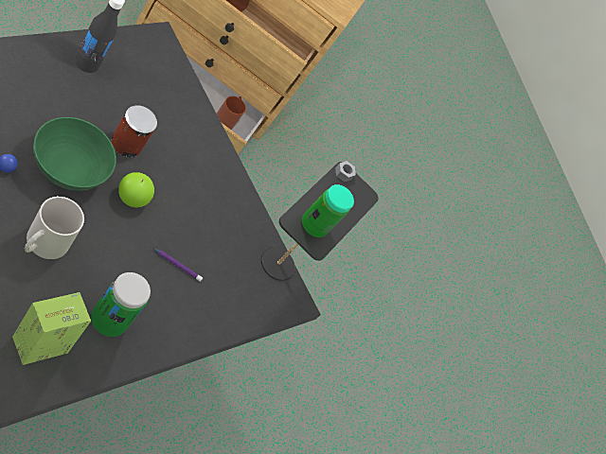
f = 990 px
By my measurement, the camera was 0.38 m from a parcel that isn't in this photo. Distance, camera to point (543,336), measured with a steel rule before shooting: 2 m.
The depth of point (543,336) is 2 m.
